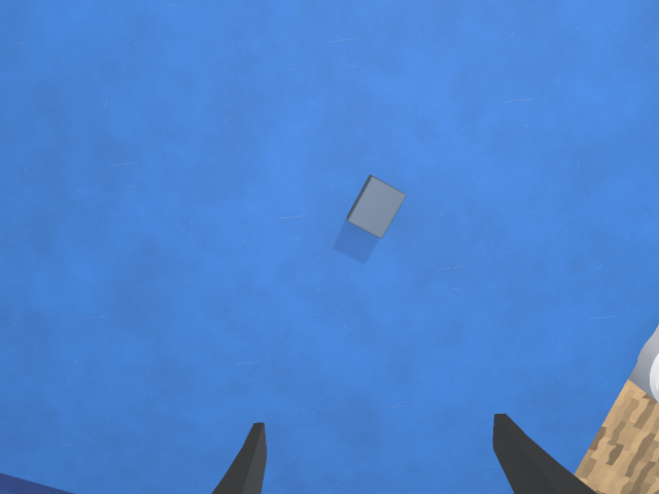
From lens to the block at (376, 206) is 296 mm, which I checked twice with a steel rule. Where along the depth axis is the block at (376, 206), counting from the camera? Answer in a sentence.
In camera coordinates, the block at (376, 206) has a depth of 296 mm.
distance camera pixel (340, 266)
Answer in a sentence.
The camera is separated from pixel (340, 266) by 331 mm.
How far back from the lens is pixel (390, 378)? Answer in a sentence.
The camera is separated from pixel (390, 378) by 354 mm.
